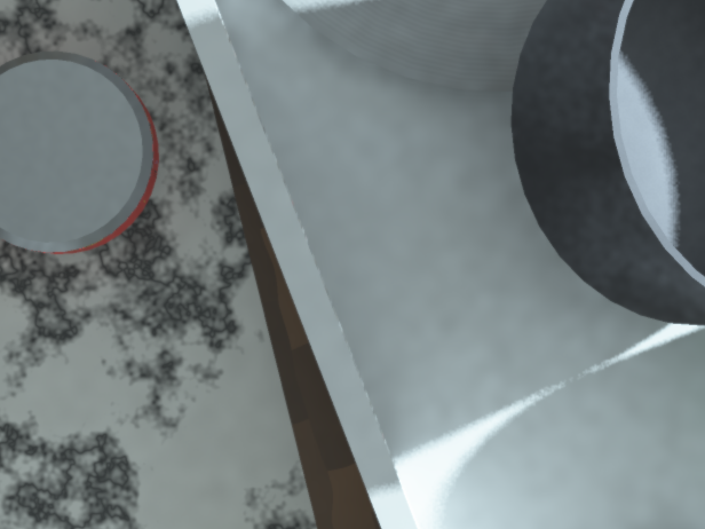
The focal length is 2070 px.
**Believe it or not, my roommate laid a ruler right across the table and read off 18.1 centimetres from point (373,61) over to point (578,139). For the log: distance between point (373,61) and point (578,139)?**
The stated value is 18.1 centimetres.

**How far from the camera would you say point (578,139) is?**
The depth is 96.5 centimetres.

